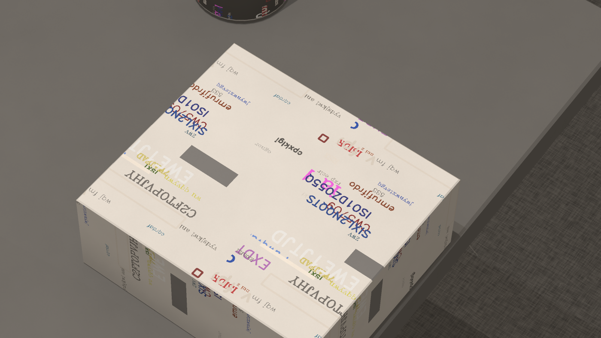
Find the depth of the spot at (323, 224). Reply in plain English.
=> Close to 110.3cm.
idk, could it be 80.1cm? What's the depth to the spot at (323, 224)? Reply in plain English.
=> The depth is 110.3cm.
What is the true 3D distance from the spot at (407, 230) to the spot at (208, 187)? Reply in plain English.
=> Estimated: 11.6cm.
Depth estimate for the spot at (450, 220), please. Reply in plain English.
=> Roughly 115.2cm.
